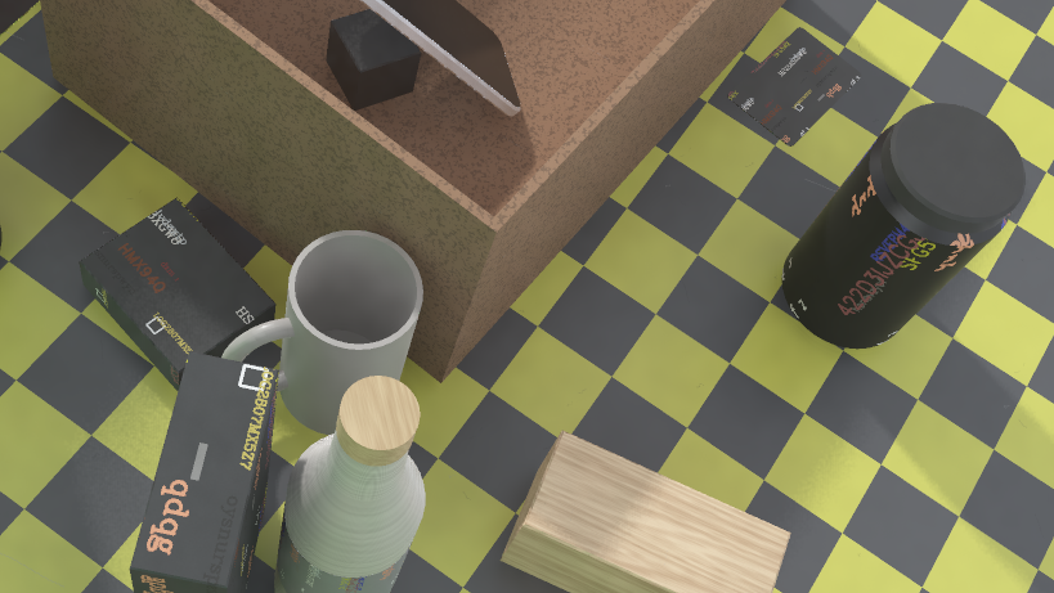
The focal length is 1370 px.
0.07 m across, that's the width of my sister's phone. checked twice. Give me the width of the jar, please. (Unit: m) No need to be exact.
About 0.08 m.
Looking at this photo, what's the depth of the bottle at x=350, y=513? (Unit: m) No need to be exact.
About 0.56 m.
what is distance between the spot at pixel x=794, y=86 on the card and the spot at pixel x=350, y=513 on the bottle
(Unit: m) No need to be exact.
About 0.5 m.
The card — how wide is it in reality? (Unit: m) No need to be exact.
About 0.05 m.
